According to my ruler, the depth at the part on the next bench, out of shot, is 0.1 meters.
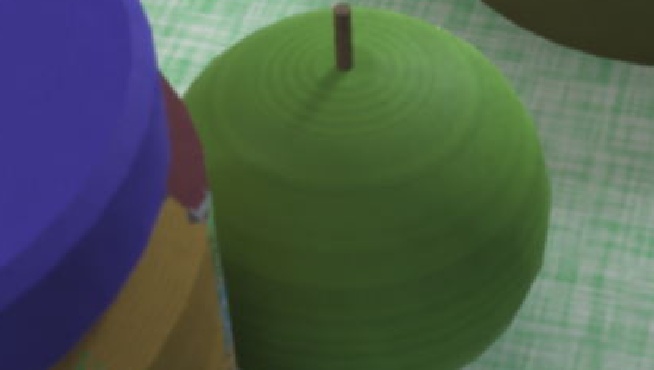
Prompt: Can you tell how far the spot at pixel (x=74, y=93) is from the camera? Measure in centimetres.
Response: 14 centimeters

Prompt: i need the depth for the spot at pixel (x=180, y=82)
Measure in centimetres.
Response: 29.1 centimeters

